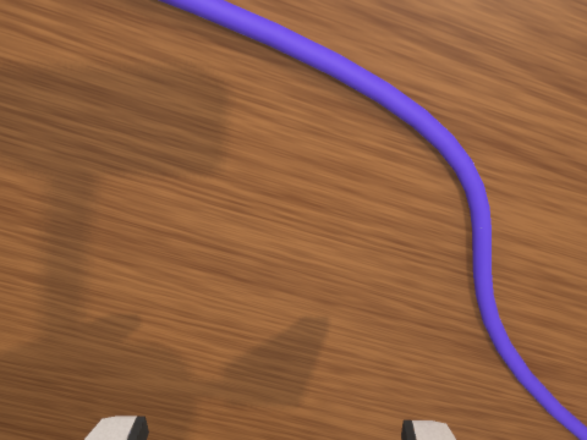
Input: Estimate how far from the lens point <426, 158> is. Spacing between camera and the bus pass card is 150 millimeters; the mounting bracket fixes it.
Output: About 158 millimeters.
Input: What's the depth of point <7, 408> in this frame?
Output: About 228 millimeters.
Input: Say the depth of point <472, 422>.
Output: About 220 millimeters.
